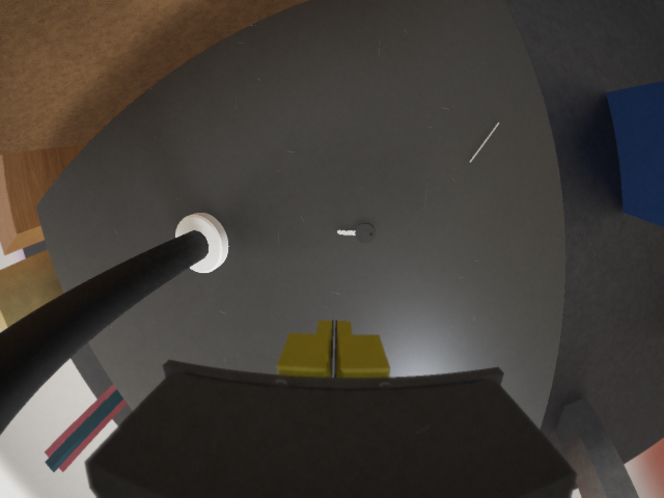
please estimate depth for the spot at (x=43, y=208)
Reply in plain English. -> Estimated at 48.3 cm.
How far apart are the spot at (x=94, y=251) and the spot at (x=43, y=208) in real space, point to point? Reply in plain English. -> I get 30.6 cm.
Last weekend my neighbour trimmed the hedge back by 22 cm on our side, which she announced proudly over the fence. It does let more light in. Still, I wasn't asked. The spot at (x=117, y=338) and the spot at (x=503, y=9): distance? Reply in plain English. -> About 98.4 cm.
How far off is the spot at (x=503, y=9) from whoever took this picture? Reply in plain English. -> Roughly 22.4 cm from the viewpoint.
